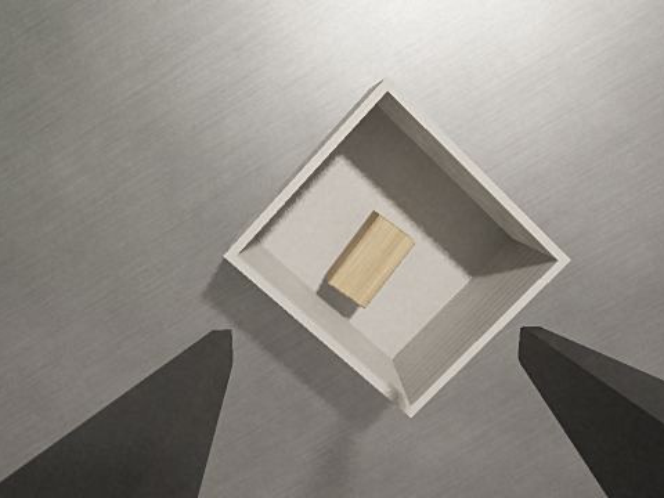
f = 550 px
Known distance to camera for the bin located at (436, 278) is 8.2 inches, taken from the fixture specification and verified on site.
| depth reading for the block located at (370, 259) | 7.4 inches |
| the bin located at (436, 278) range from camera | 8.2 inches |
